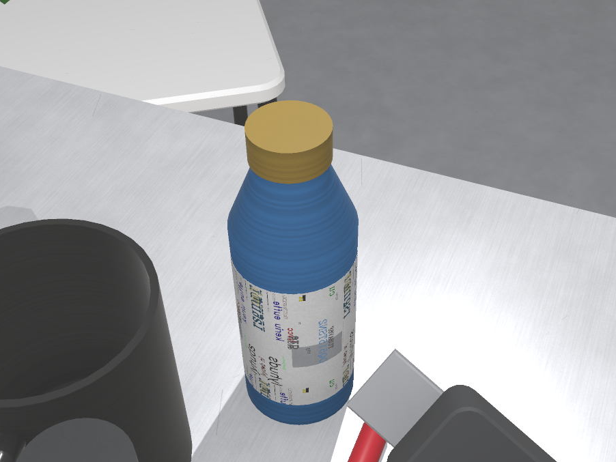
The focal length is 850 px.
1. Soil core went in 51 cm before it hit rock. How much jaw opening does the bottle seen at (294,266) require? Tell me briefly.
The bottle seen at (294,266): about 4.7 cm.
